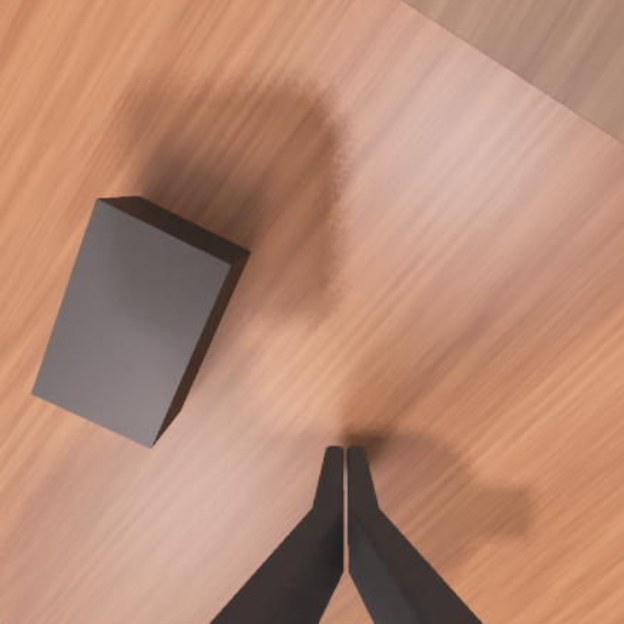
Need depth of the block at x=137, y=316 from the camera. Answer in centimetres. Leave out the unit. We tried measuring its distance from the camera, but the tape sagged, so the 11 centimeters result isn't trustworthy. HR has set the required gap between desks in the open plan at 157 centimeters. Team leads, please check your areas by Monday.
10
